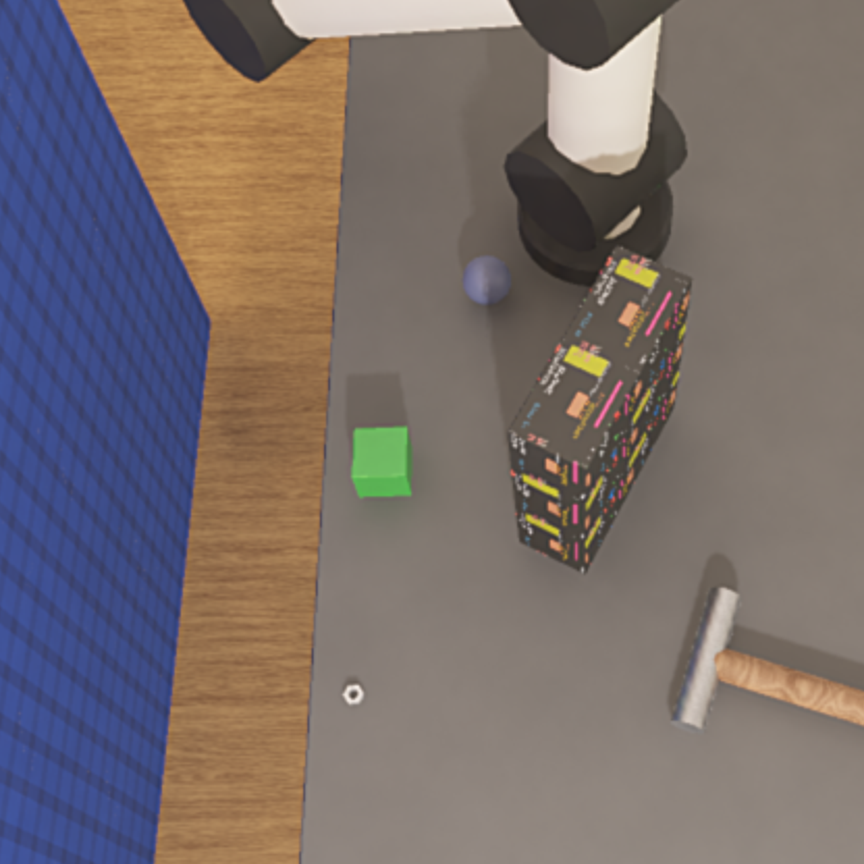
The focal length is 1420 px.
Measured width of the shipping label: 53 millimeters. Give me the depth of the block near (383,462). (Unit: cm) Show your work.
Physical size ≈ 4.5 cm
Opposite edges: (354, 462), (410, 462)
Apparent size = 410 − 354 = 56 px
Depth = focal length × physical size / apparent size = 1420 × 4.5 / 56 = 114.1 cm
